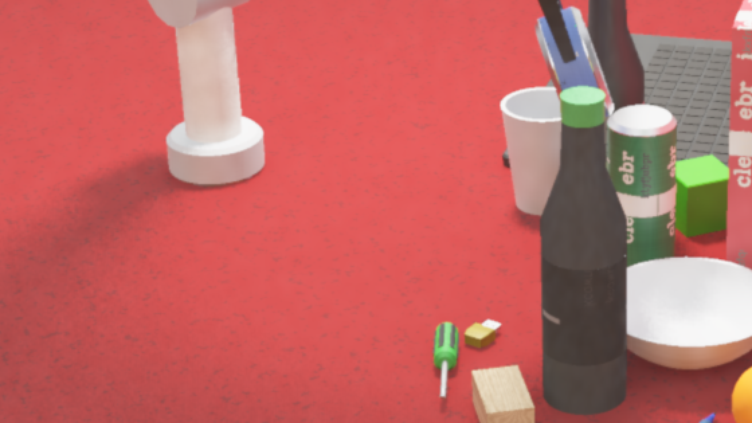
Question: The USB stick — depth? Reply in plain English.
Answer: The scene depth at the USB stick is 155 cm.

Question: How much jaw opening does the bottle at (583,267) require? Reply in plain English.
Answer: In reality, the bottle at (583,267) is 6 cm wide.

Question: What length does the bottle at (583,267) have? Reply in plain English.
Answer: The longest visible dimension of the bottle at (583,267) is 24 cm.

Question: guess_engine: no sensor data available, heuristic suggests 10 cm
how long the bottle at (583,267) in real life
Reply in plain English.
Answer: The true length of the bottle at (583,267), not its pixel size, is 24 cm.

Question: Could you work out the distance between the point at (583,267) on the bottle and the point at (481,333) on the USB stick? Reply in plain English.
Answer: A string stretched from the point at (583,267) on the bottle to the point at (481,333) on the USB stick would measure 17 cm.

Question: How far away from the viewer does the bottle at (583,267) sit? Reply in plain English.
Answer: The scene depth at the bottle at (583,267) is 142 cm.

